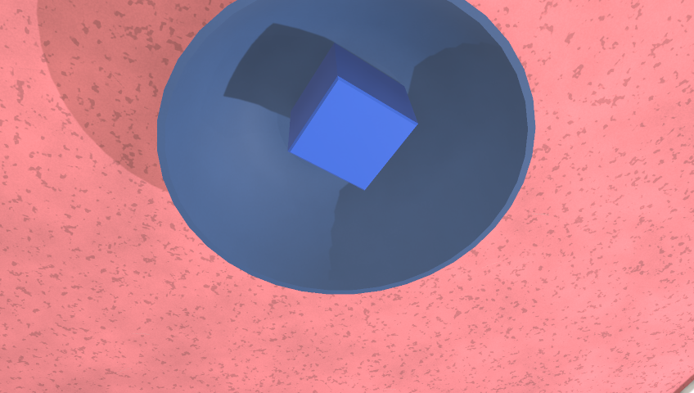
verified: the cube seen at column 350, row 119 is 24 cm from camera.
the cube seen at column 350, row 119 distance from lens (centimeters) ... 24
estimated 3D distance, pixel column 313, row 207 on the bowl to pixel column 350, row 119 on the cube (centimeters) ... 9.6
